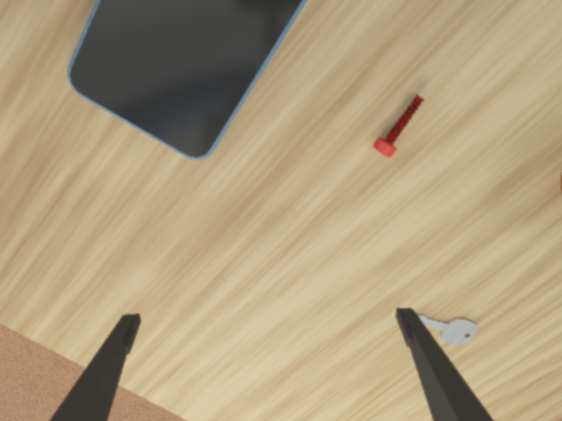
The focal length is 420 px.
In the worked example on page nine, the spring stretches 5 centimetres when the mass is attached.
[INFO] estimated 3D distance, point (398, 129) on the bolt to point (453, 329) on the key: 14.6 centimetres
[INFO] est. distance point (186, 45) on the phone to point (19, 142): 10.3 centimetres
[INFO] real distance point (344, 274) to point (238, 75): 13.2 centimetres
